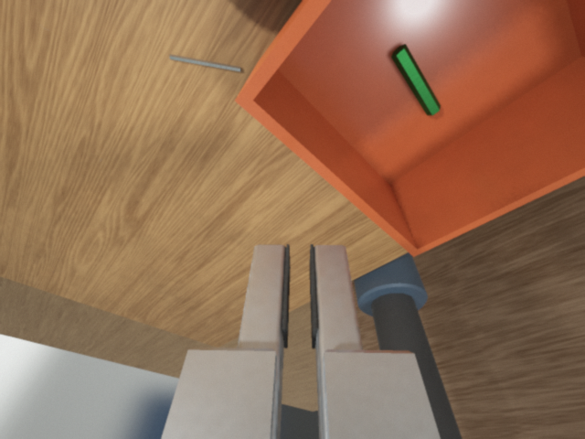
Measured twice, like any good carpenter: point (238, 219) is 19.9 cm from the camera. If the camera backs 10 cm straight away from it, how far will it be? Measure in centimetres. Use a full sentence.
That comes to 29.9 cm.

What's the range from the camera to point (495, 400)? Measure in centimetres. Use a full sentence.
Point (495, 400) is at a depth of 31.3 cm.

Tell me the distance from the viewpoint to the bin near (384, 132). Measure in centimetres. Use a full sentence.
The bin near (384, 132) sits 14.5 cm from the camera.

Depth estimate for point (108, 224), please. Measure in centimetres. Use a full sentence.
Measured from the camera, point (108, 224) is 20.8 cm away.

